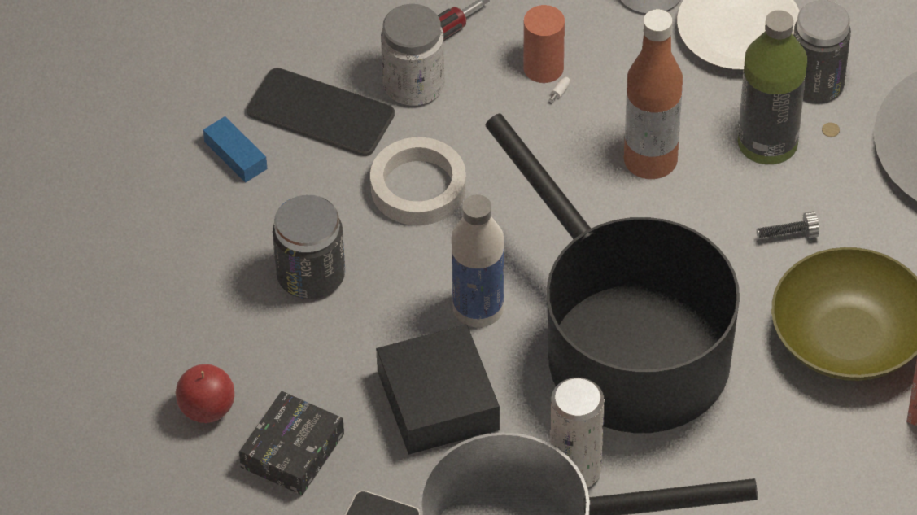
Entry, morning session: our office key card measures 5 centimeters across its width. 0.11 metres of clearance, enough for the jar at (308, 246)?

yes

